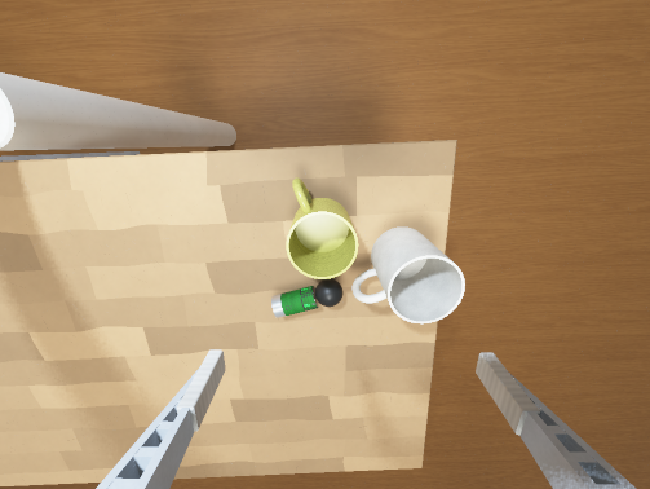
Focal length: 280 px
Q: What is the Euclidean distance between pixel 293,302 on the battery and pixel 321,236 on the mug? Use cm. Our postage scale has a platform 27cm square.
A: 10cm
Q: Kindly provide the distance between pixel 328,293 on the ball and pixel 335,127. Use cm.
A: 96cm
